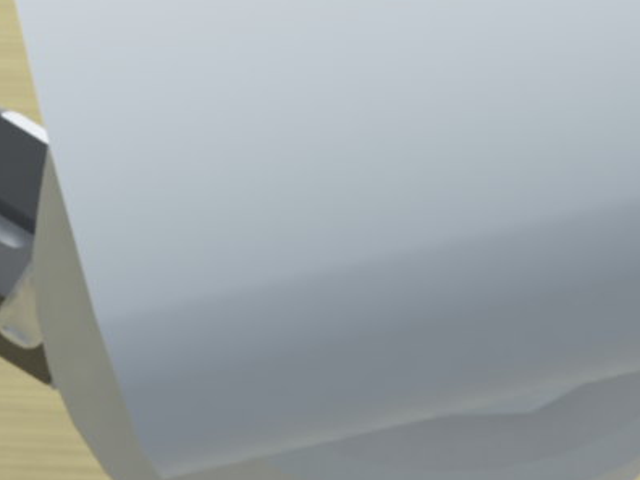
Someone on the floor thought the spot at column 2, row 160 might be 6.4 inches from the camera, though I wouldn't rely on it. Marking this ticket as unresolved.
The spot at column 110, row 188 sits 12.9 inches from the camera.
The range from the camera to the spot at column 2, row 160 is 21.3 inches.
